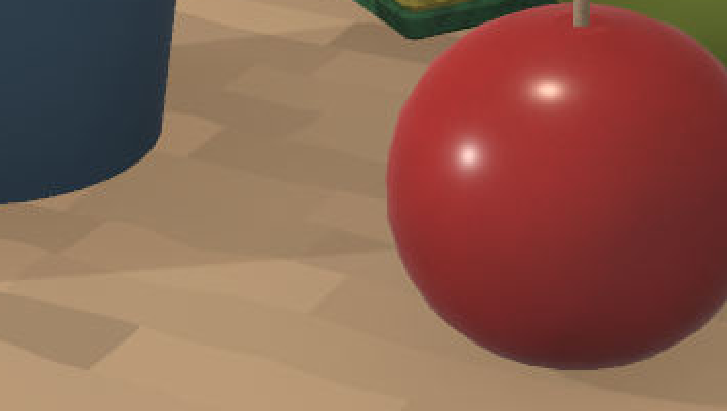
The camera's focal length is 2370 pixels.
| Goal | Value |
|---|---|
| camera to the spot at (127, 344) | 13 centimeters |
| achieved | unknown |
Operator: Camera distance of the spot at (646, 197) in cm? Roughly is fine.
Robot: ~35 centimeters
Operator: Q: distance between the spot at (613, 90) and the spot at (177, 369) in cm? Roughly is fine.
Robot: ~9 centimeters
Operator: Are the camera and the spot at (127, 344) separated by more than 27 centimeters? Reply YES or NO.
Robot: YES
